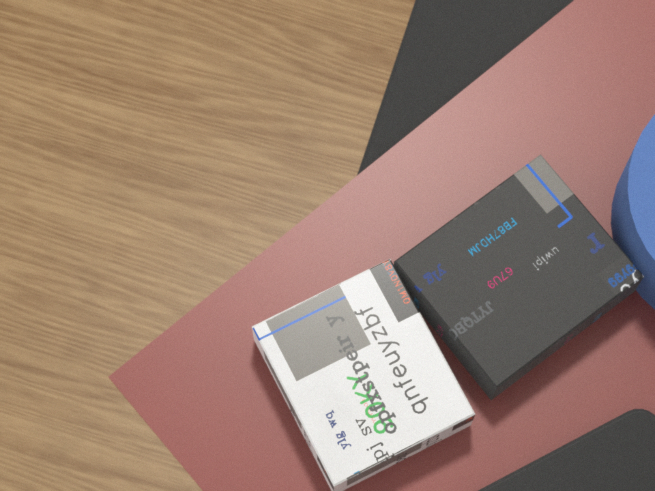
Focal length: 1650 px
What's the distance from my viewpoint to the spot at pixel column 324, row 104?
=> The spot at pixel column 324, row 104 sits about 171.3cm away.
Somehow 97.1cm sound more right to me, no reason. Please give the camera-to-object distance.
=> About 171.3cm.
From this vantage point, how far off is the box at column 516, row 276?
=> That's 75.5cm.
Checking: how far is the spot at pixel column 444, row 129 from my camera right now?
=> The camera is 80.6cm from the spot at pixel column 444, row 129.
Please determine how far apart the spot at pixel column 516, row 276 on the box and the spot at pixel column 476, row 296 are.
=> Roughly 2.1cm in a straight line.
